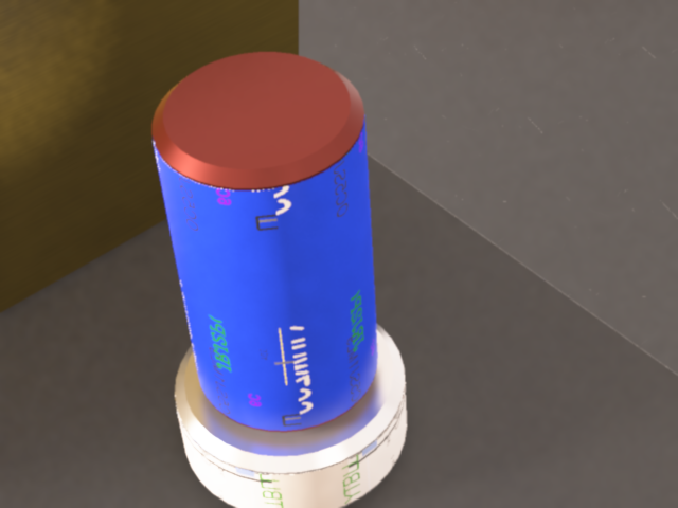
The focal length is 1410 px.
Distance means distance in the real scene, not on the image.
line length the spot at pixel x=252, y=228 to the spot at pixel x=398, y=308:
172 millimeters.
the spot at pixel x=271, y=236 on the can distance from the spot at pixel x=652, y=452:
187 millimeters.
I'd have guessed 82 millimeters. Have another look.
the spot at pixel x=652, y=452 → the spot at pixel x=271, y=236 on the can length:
187 millimeters.
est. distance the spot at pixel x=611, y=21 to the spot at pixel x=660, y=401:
1836 millimeters.
